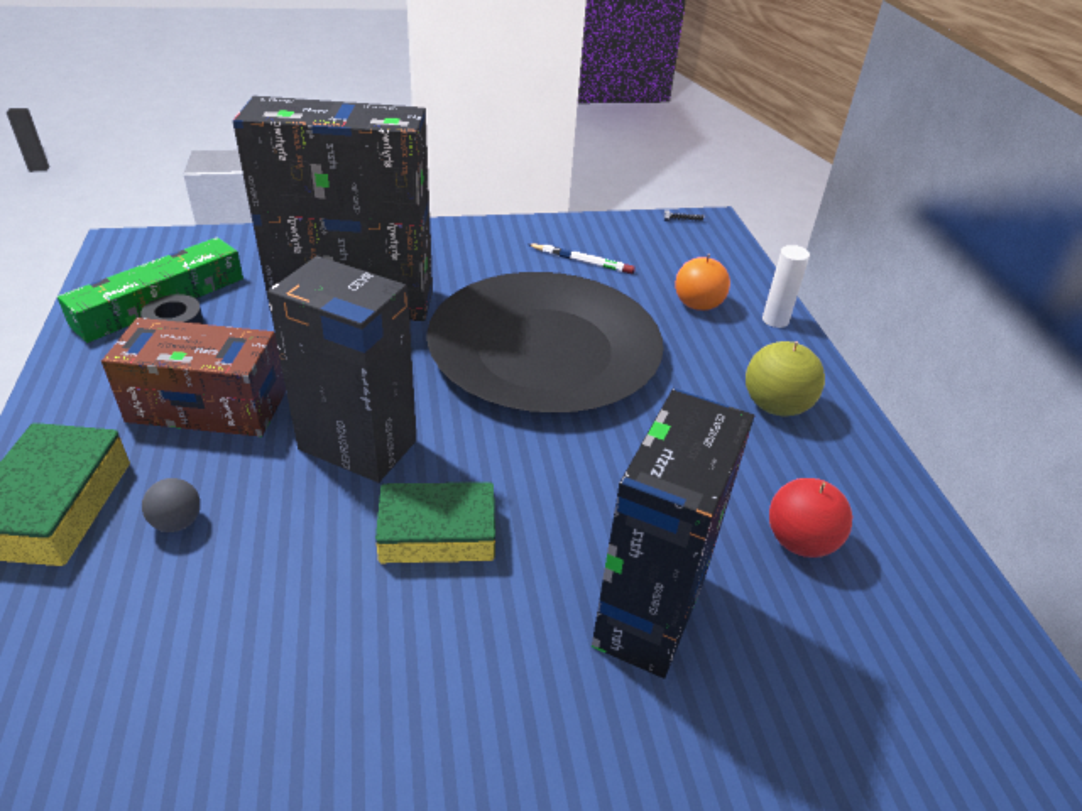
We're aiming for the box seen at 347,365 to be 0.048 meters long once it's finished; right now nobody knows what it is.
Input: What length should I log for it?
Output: 0.181 meters
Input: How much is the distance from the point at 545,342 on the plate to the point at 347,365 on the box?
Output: 0.287 meters
